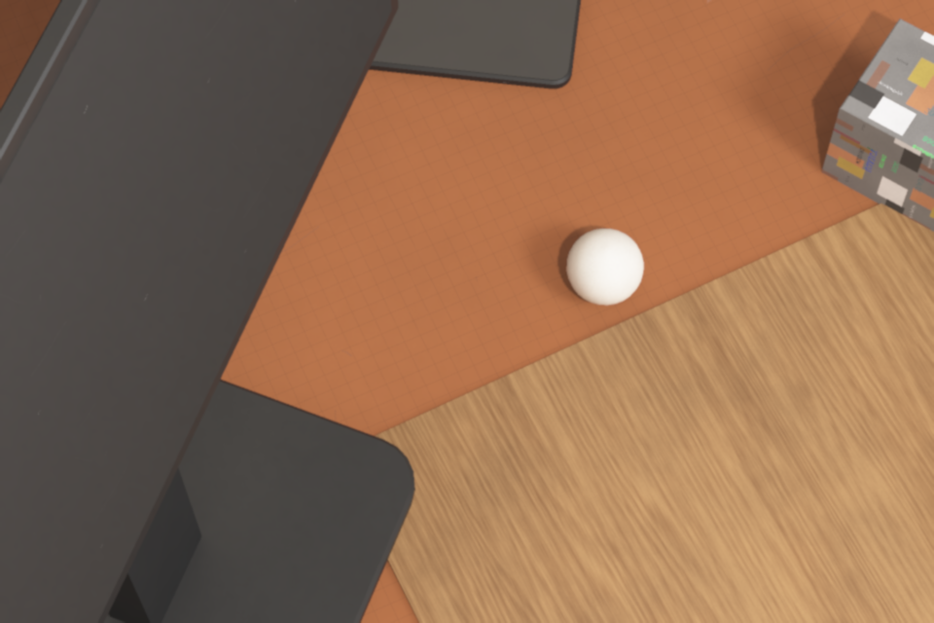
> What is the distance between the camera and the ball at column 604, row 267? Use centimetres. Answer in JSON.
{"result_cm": 117.9}
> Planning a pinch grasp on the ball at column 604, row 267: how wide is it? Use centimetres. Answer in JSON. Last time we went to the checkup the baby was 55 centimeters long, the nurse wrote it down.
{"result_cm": 3.9}
